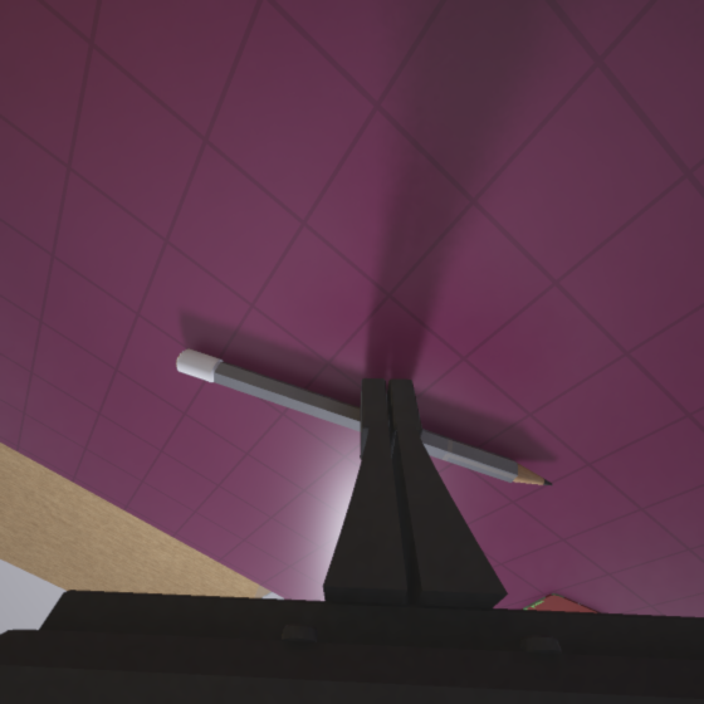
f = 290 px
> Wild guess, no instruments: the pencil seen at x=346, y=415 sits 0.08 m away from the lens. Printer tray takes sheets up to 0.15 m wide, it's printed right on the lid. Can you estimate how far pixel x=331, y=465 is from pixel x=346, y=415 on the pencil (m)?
It comes to 0.037 m.
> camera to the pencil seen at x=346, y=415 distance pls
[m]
0.1 m, roughly.
